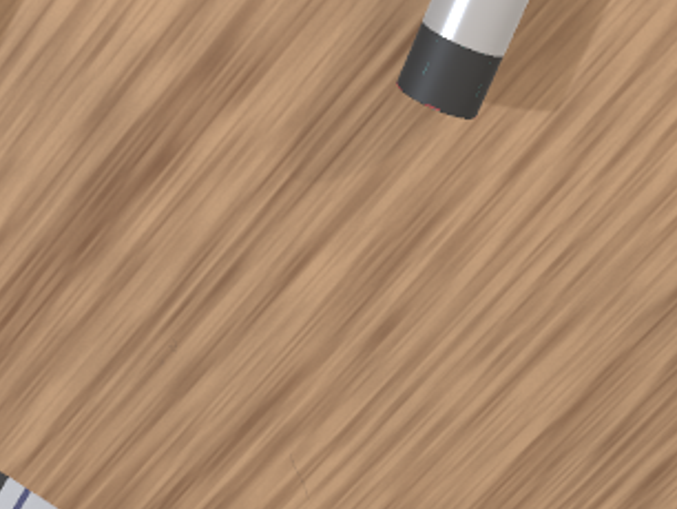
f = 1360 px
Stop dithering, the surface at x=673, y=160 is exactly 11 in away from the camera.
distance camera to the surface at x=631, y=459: 12 in.
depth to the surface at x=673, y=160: 11 in.
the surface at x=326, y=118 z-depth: 11 in.
